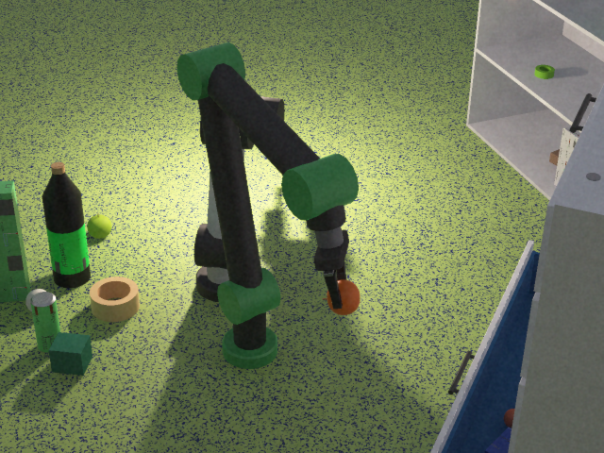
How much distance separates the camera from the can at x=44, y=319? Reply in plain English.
The depth of the can at x=44, y=319 is 2.3m.
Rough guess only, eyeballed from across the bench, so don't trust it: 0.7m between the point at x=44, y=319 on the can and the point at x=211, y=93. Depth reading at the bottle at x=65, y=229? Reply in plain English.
The range from the camera to the bottle at x=65, y=229 is 2.47m.
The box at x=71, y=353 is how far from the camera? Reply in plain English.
The box at x=71, y=353 has a depth from the camera of 2.26m.
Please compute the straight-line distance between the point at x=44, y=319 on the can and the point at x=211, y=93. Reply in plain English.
In the real scene, the point at x=44, y=319 on the can and the point at x=211, y=93 are separated by 0.64m, point to point.
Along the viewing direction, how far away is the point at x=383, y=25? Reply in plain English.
The camera depth at the point at x=383, y=25 is 3.92m.
